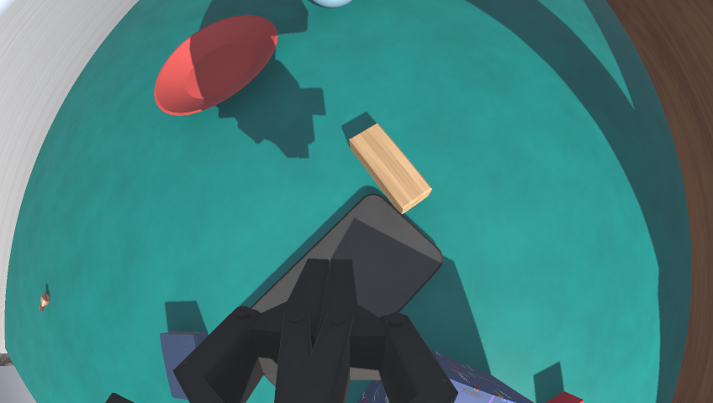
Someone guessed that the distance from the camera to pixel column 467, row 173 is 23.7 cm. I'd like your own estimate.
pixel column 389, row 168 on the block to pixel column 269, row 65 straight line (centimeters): 17.6
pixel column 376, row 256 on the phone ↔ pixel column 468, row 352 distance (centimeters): 10
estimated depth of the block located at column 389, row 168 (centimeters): 19.2
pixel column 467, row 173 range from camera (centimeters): 20.8
